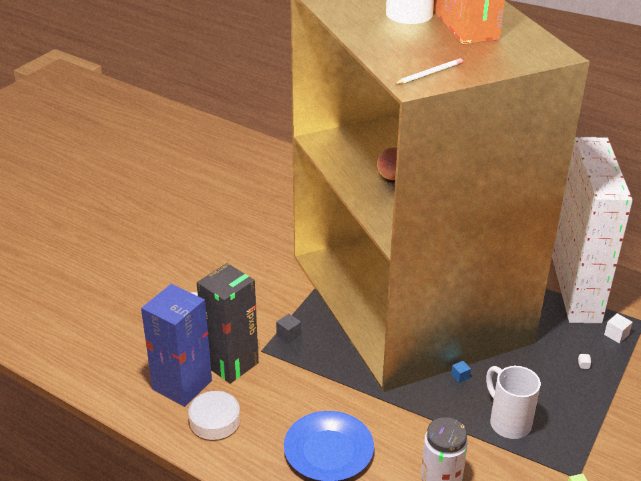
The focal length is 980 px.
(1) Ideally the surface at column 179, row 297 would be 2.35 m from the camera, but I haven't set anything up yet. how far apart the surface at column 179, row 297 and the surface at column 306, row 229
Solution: approximately 0.42 m
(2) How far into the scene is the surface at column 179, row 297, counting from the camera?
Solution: approximately 1.61 m
